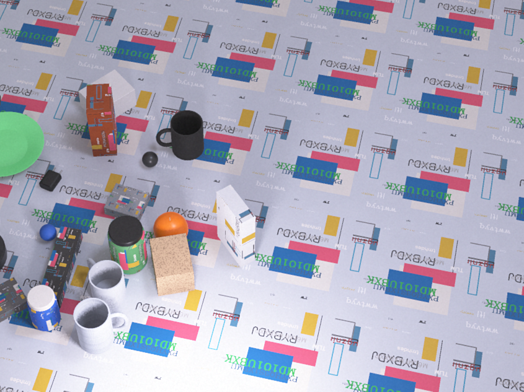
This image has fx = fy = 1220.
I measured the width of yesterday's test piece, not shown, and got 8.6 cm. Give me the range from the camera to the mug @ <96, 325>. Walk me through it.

True size ≈ 11.1 cm
Endpoints: (75, 308), (114, 339)
Size in the image = √((114 − 75)² + (339 − 308)²) = 50 px
Depth = focal length × true size / size in the image = 1220 × 11.1 / 50 = 270.8 cm
